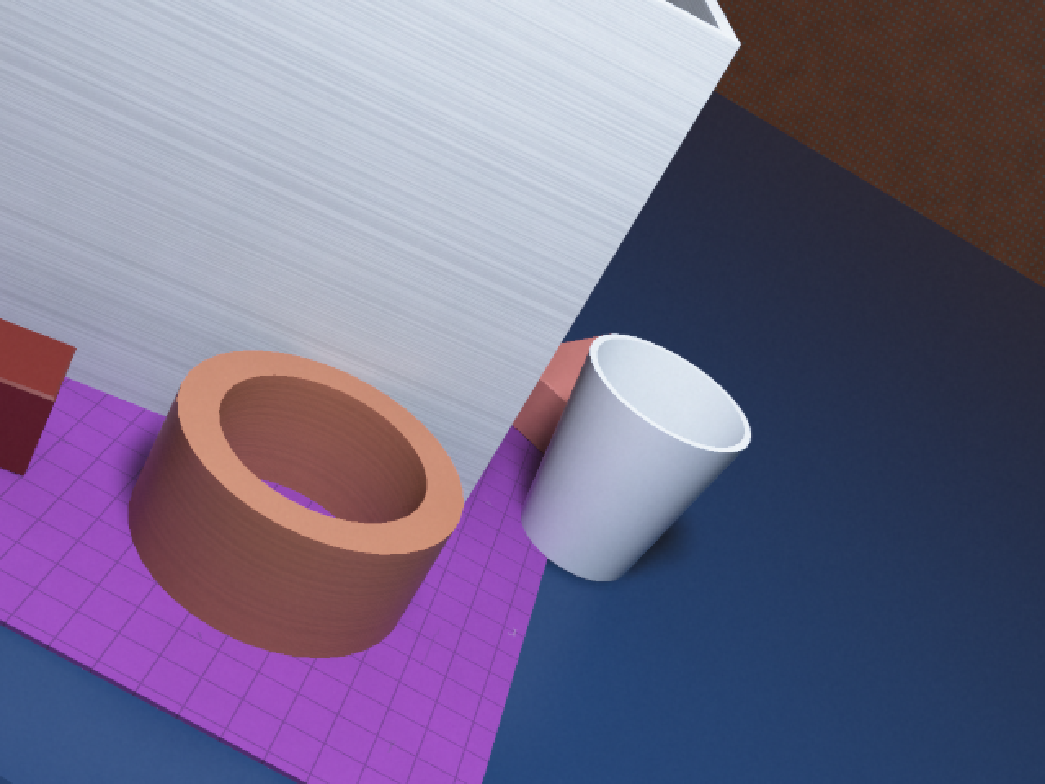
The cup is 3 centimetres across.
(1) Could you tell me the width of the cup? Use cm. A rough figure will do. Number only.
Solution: 3
